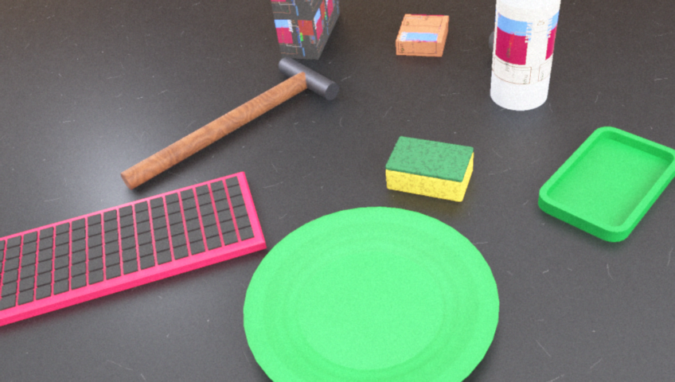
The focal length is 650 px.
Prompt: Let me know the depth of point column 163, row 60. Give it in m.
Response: 1.076

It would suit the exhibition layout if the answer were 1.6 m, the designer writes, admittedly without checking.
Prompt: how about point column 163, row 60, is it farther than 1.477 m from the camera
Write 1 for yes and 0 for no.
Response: 0

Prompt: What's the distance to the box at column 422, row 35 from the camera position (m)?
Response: 0.999

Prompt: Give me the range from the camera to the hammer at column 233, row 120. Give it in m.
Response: 0.899

